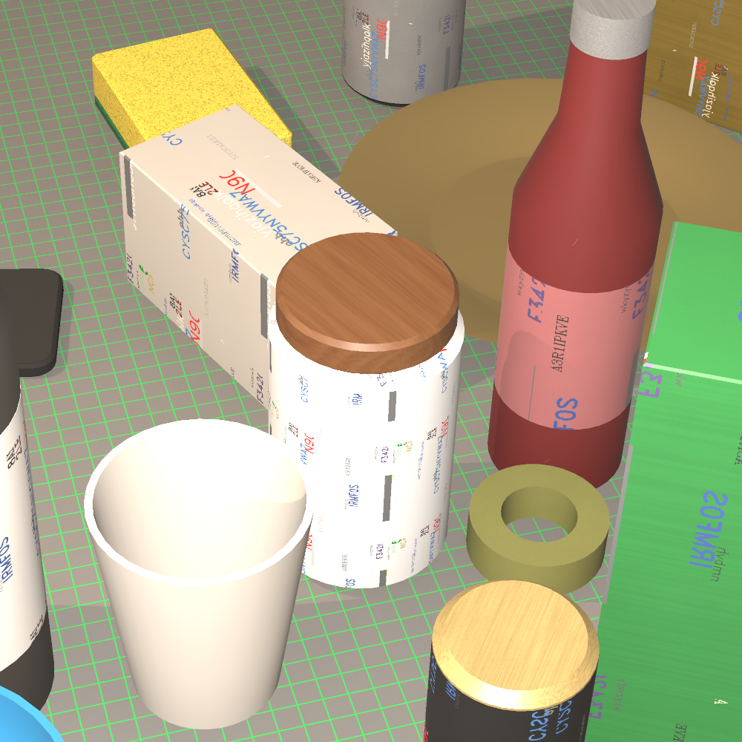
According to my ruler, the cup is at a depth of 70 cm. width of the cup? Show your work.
Depth ≈ 70.0 cm, as given
Endpoints: (109, 600), (306, 542)
Size in the image = √((306 - 109)² + (600 - 542)²) = 205 px
Focal length ≈ 1940 px
Real size = depth × size in the image / focal length = 70.0 × 205 / 1940 = 7.4 cm
